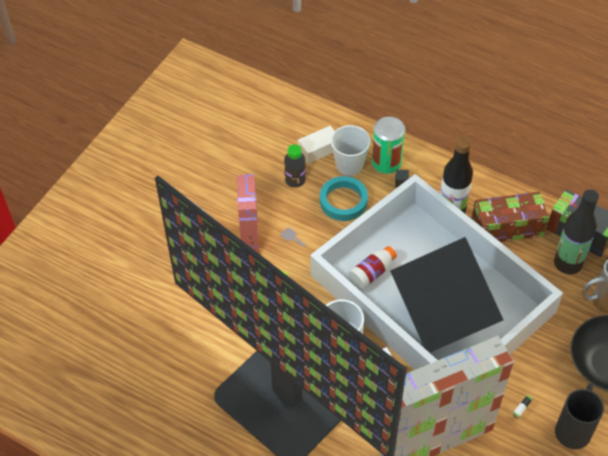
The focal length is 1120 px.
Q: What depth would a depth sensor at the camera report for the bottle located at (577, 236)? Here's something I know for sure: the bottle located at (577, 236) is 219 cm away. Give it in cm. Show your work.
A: Depth ≈ 219.0 cm (your figure)
So the depth is 219.0 cm.
